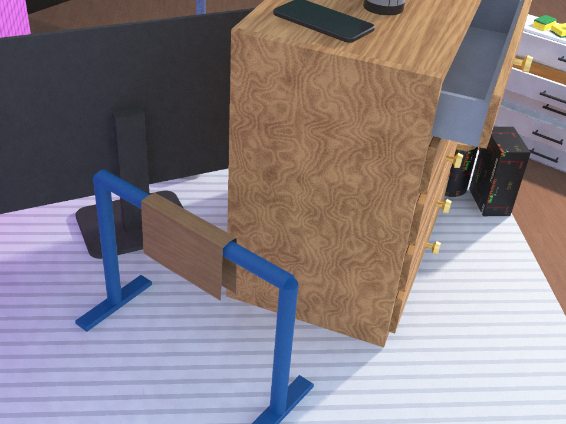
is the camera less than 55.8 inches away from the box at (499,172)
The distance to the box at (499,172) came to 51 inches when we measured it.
yes
